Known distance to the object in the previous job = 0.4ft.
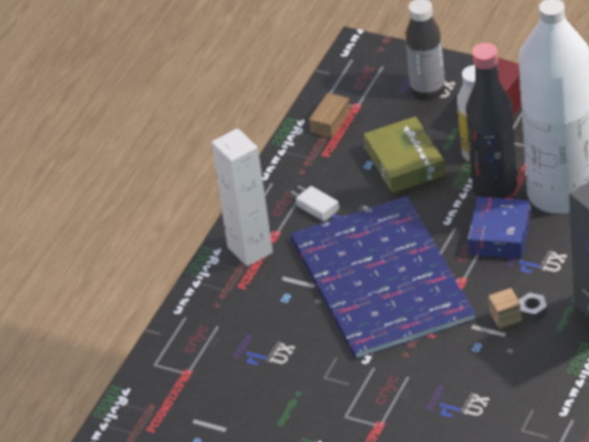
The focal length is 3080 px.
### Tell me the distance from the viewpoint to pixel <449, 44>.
Its depth is about 17.8ft.

